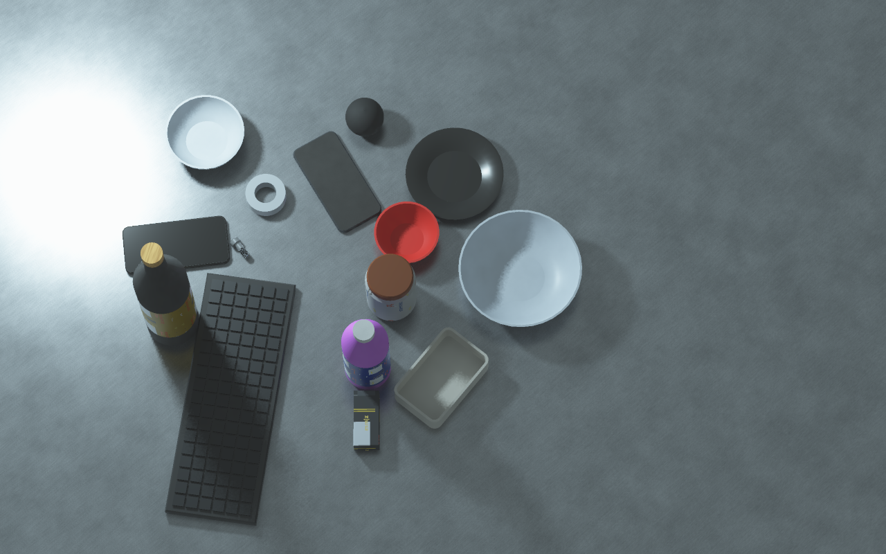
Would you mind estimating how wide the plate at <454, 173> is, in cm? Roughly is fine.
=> about 14 cm
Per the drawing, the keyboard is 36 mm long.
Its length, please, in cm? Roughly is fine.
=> It looks closer to 36 cm, so I'd double-check that 36 mm.
